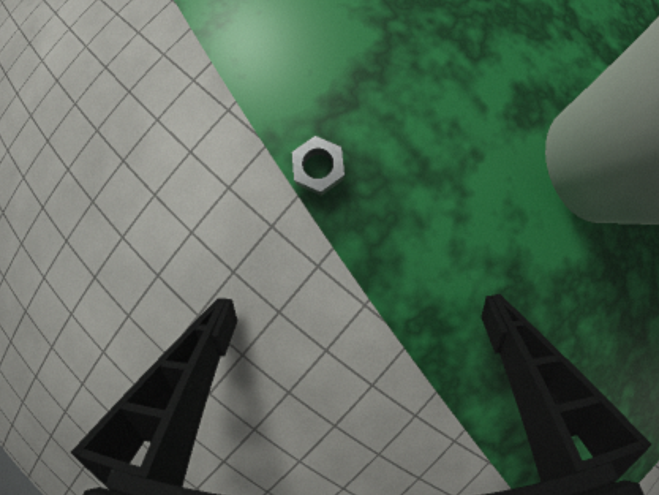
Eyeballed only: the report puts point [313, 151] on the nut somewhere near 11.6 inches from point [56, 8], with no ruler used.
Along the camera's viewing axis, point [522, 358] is 4 inches out.
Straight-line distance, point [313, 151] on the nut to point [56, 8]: 7.8 inches.
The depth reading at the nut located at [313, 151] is 5.6 inches.
